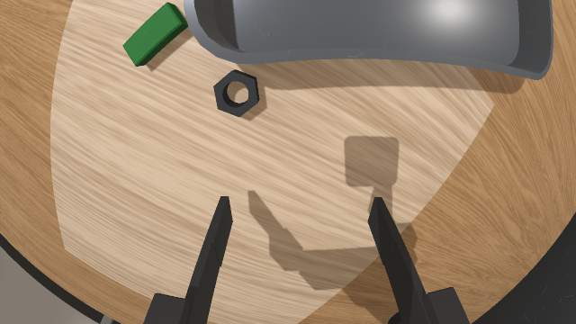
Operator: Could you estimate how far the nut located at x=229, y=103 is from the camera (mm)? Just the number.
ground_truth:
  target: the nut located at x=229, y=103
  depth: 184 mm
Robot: 184
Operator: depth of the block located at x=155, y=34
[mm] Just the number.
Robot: 148
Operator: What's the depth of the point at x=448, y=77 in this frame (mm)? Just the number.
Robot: 186
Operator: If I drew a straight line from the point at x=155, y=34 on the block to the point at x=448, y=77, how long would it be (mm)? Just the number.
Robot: 269
